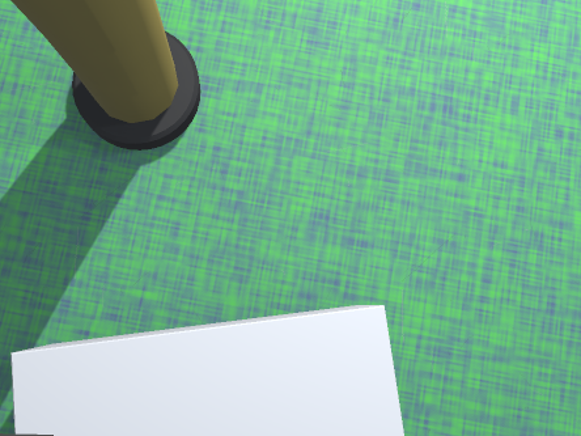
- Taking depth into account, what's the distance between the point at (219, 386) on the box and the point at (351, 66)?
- ~10.1 inches
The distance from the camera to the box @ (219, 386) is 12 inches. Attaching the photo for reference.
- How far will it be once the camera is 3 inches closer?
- 9 inches
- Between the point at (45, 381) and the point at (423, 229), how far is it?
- ~10.6 inches
